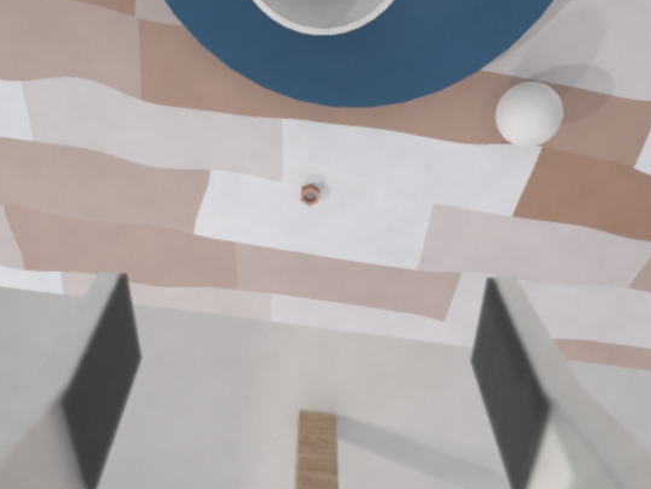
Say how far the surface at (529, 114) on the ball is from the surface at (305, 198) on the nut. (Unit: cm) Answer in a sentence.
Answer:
Going straight from the surface at (529, 114) on the ball to the surface at (305, 198) on the nut covers 15.7 cm.
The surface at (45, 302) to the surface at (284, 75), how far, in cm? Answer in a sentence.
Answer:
From the surface at (45, 302) to the surface at (284, 75) it is 143.8 cm.
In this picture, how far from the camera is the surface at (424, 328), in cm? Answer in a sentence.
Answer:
Along the camera's viewing axis, the surface at (424, 328) is 50.3 cm out.
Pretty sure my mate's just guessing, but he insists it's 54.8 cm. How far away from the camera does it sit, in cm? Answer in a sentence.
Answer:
Relative to the camera, the surface at (424, 328) sits at a depth of 50.3 cm.
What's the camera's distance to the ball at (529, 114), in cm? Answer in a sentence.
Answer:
The ball at (529, 114) is at a depth of 36.8 cm.
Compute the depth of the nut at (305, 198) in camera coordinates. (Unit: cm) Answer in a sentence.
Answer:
Measured from the camera, the nut at (305, 198) is 43.5 cm away.
